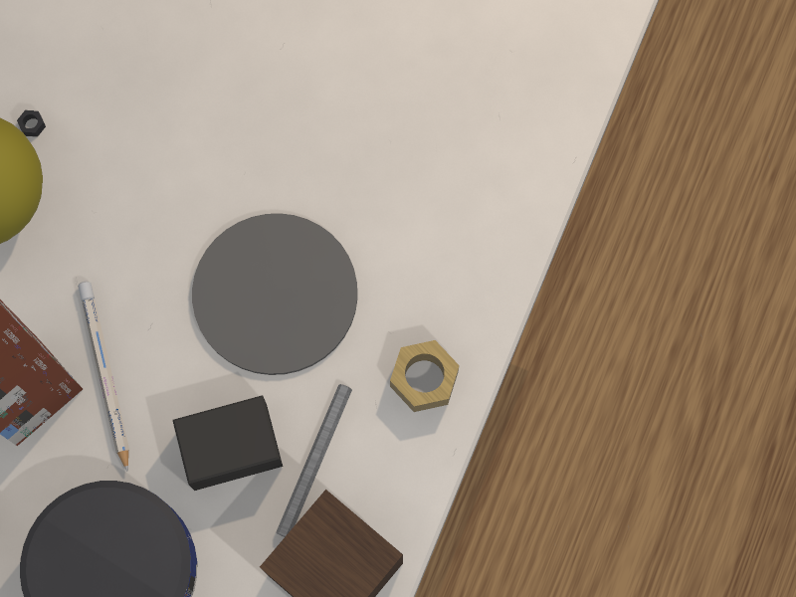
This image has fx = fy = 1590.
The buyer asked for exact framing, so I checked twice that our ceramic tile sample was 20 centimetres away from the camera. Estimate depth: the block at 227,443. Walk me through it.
True size ≈ 4.8 cm
Edges: (181, 455), (272, 430)
Apparent size = √((272 − 181)² + (455 − 430)²) = 94 px
Distance = focal length × true size ÷ apparent size = 1590 × 4.8 ÷ 94 = 81.2 cm
